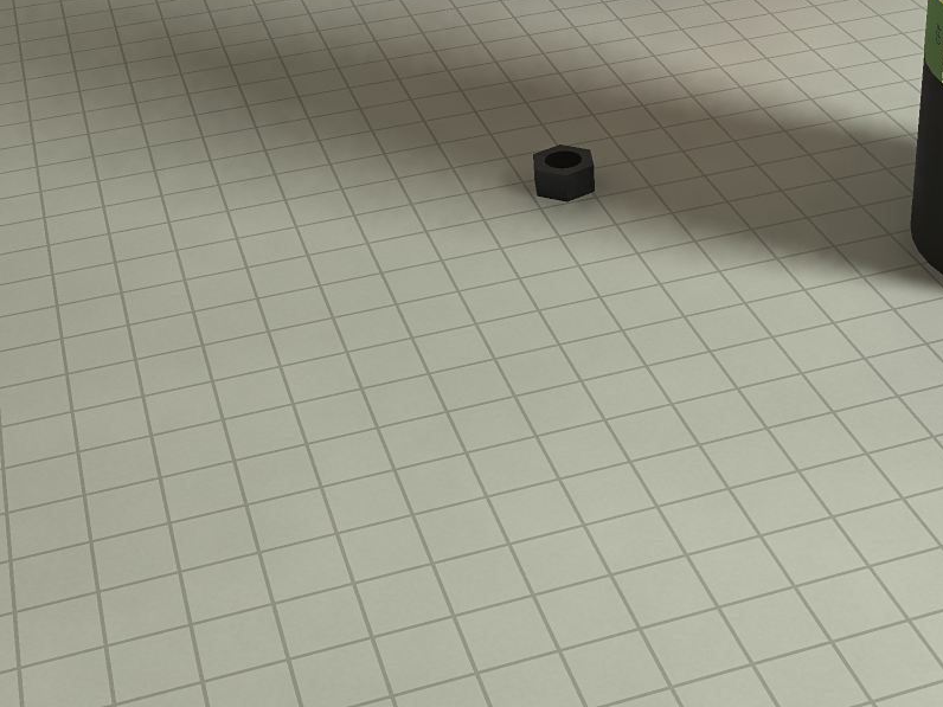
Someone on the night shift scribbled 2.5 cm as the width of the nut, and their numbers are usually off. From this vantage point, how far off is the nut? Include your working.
True size ≈ 1.3 cm
Opposite edges: (534, 172), (594, 172)
Apparent size = 594 − 534 = 60 px
Focal length ≈ 1670 px
Distance = focal length × true size / apparent size = 1670 × 1.3 / 60 = 36.2 cm
